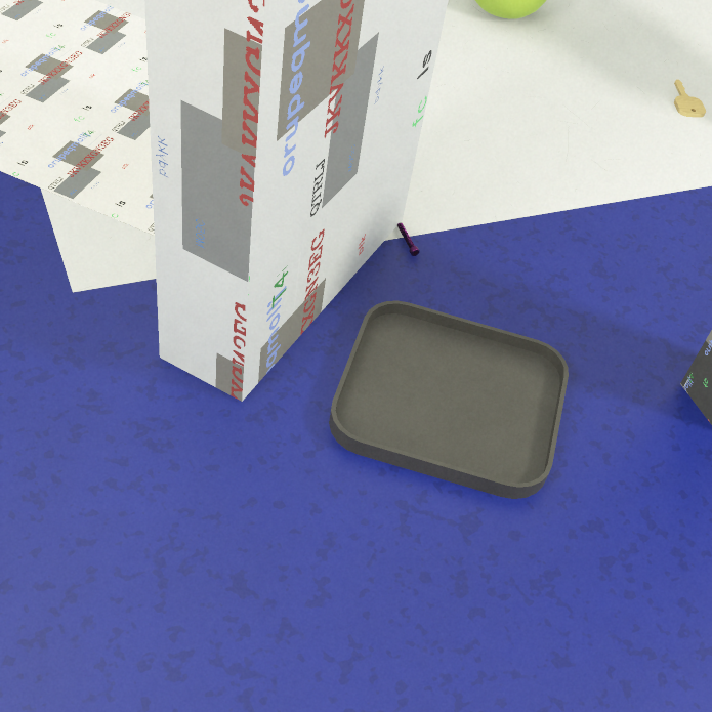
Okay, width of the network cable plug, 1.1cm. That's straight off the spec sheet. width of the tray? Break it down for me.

Depth: about 58.4 cm
Opposite edges: (345, 367), (558, 429)
Size in pixels = sqrt((558 - 345)^2 + (429 - 367)^2) = 222 px
Focal length: about 1000 px
True size = depth * size in pixels / focal length = 58.4 * 222 / 1000 = 13.0 cm
